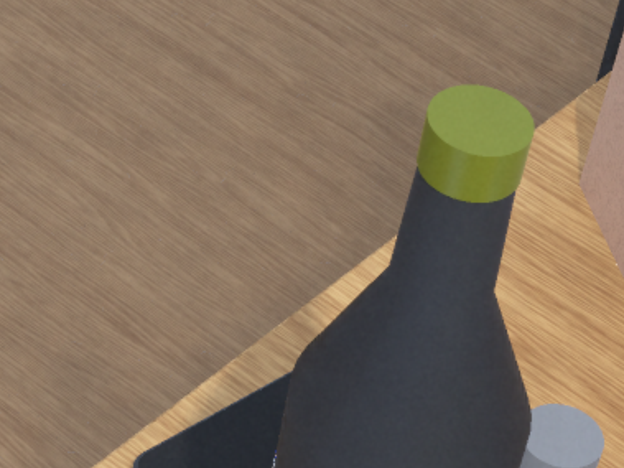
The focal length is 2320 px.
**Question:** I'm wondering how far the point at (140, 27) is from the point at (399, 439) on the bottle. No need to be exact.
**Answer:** 1.99 m

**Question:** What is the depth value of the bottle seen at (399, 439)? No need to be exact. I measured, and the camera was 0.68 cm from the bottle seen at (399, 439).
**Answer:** I think there's been a mix-up: it looks like 0.68 m, not 0.68 cm.

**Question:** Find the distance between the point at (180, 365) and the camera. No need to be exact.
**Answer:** 2.27 m

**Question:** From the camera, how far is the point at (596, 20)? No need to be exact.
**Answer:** 2.77 m

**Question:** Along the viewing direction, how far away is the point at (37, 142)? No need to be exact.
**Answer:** 2.47 m

